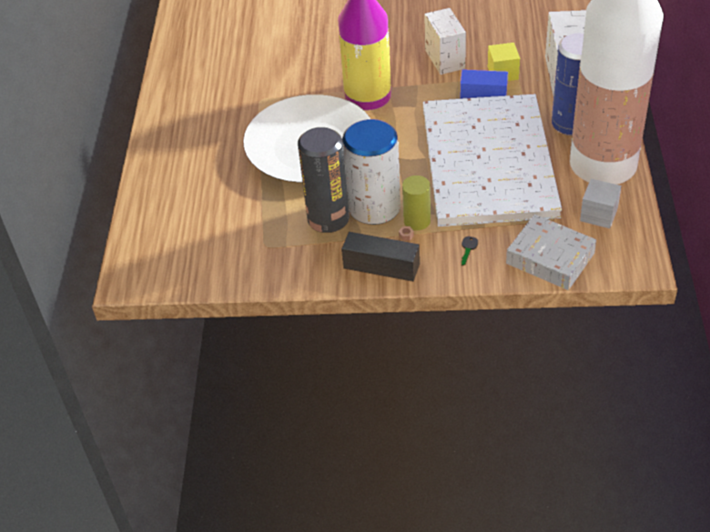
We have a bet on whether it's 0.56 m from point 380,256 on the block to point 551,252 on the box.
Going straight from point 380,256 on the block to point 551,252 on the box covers 0.2 m.
